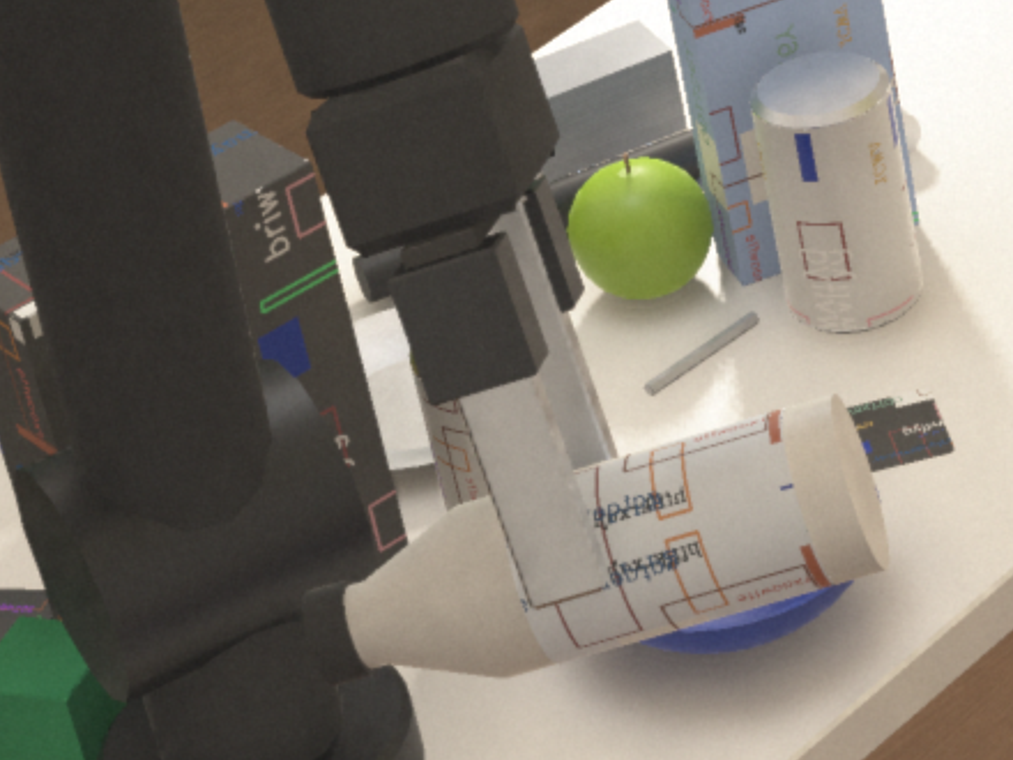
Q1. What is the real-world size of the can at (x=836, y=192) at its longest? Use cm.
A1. 13.3 centimeters

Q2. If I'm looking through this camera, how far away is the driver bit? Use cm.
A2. 195.5 centimeters

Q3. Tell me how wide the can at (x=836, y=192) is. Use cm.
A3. 6.5 centimeters

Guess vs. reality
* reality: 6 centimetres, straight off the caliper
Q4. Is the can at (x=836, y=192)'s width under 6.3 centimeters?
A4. yes

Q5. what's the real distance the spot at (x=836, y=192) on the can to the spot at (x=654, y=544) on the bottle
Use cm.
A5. 67.9 centimeters

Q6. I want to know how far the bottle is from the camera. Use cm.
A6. 110.8 centimeters

